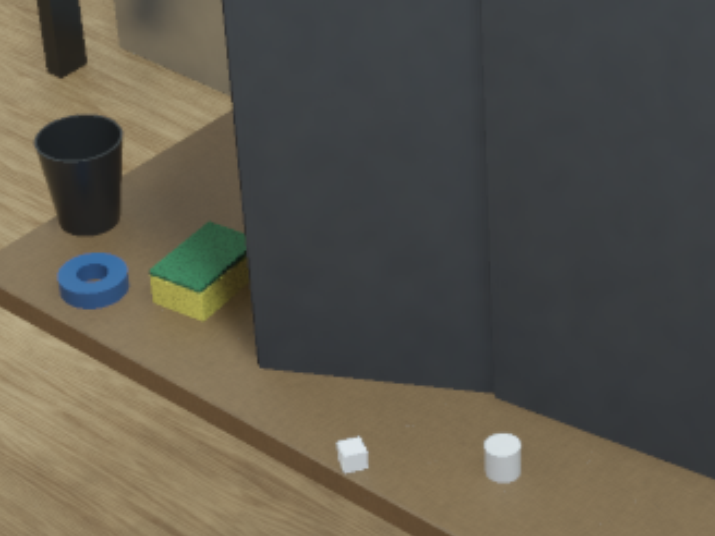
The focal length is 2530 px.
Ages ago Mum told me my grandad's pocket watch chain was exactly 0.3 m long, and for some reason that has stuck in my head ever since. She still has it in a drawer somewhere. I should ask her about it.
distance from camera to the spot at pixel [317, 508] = 3.3 m
